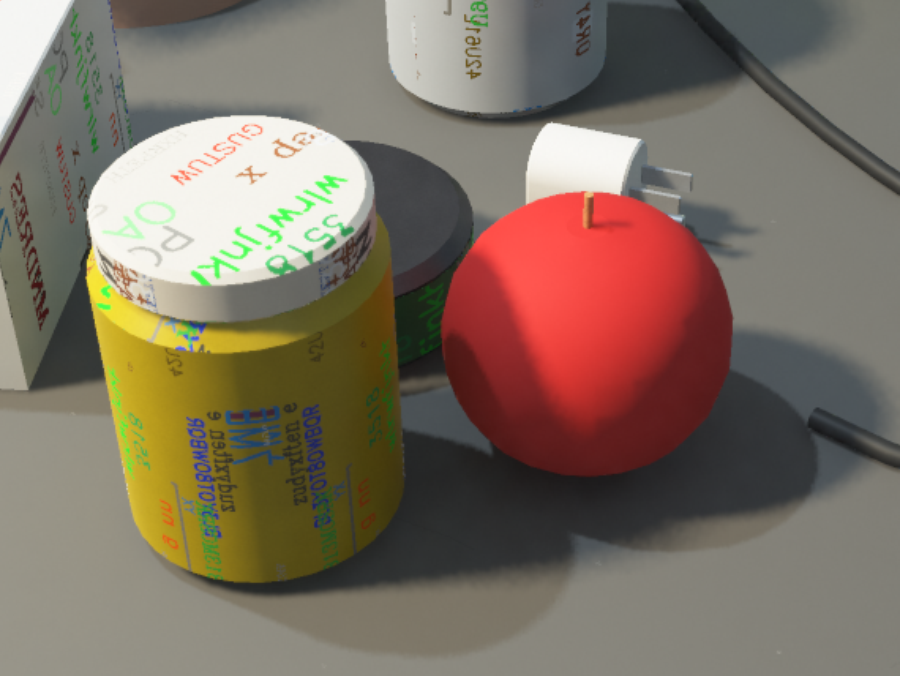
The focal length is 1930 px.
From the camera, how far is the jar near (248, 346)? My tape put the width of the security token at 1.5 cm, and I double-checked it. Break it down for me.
Actual size ≈ 7.4 cm
Edges: (105, 375), (393, 323)
Apparent size = √((393 − 105)² + (375 − 323)²) = 293 px
Distance from the camera = focal length × actual size / apparent size = 1930 × 7.4 / 293 = 48.7 cm
